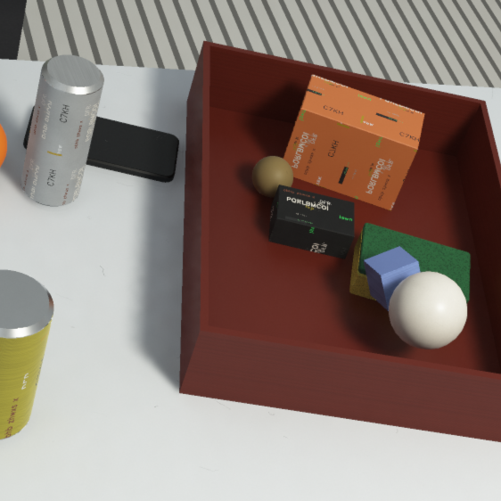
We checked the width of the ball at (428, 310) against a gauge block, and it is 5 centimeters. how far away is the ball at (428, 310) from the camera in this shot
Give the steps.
Actual size ≈ 5.0 cm (given)
Endpoints: (400, 283), (455, 338)
Apparent size = √((455 − 400)² + (338 − 283)²) = 78 px
Focal length ≈ 1340 px
Depth = focal length × actual size ÷ apparent size = 1340 × 5.0 ÷ 78 = 85.9 cm
